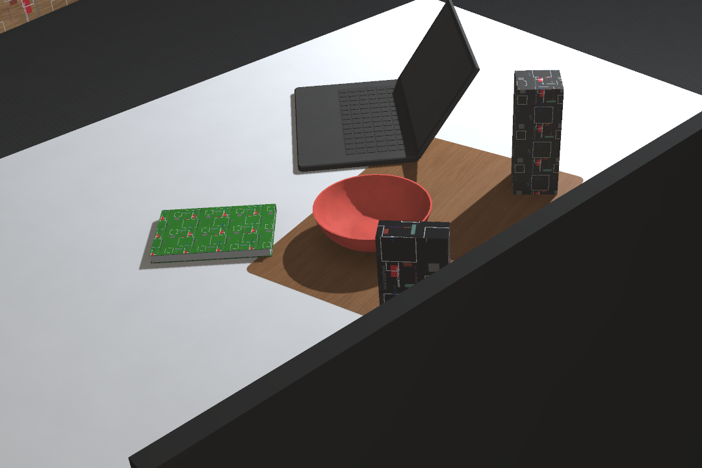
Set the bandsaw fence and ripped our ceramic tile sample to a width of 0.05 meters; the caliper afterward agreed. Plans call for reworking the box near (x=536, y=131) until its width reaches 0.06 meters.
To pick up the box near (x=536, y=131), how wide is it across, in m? 0.08 meters
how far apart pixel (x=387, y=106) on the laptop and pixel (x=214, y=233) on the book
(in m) 0.5 meters
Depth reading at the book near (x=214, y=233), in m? 1.54 meters
